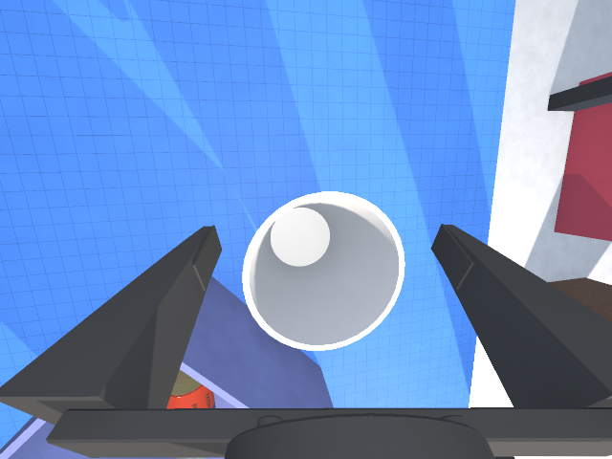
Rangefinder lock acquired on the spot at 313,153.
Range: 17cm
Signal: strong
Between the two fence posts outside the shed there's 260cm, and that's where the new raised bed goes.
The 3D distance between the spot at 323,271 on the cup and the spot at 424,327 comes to 12cm.
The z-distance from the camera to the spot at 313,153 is 17cm.
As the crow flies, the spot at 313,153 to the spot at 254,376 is 14cm.
